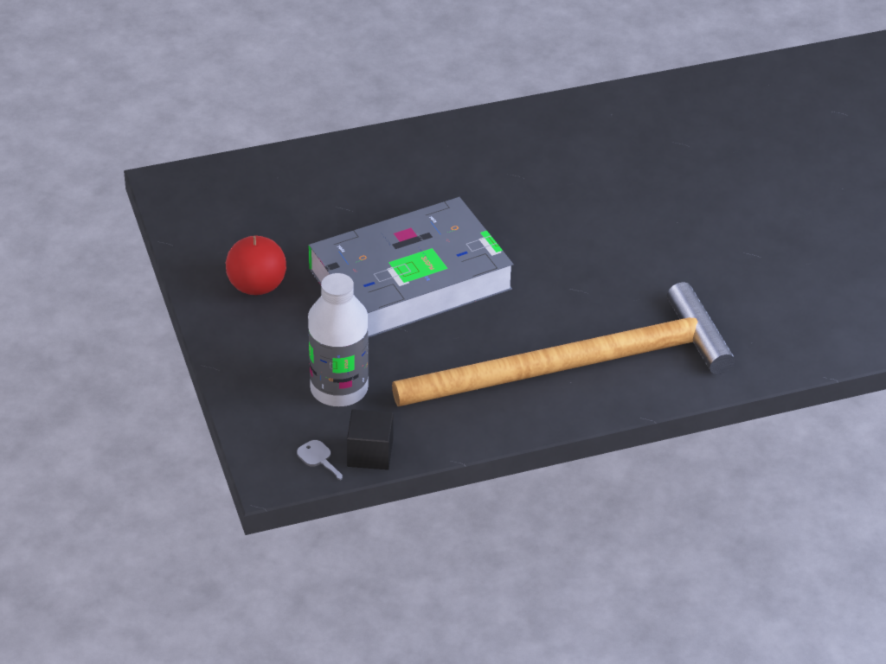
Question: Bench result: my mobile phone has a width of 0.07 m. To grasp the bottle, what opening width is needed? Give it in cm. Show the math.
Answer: Distance from the camera ≈ 208.5 cm
Endpoints: (309, 339), (367, 339)
Size in pixels = 367 - 309 = 58 px
Focal length ≈ 2200 px
Actual size = distance from the camera × size in pixels / focal length = 208.5 × 58 / 2200 = 5.5 cm
